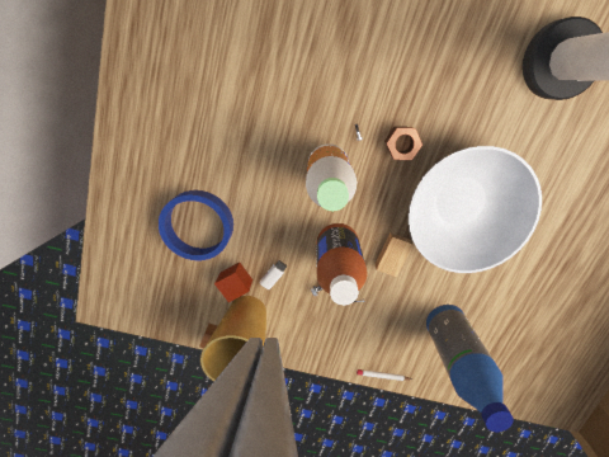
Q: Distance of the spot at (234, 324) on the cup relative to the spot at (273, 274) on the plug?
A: Around 8.9 cm
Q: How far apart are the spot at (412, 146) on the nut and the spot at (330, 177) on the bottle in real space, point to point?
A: Around 15.5 cm
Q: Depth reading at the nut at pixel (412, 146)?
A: Around 46.8 cm
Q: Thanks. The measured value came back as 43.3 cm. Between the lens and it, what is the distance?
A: 43.3 cm
